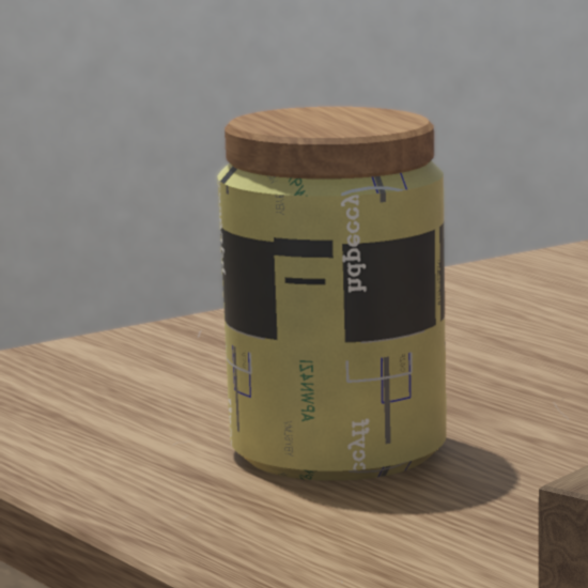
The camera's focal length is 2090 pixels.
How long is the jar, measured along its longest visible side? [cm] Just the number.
14.4
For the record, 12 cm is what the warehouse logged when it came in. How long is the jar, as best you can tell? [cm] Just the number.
12
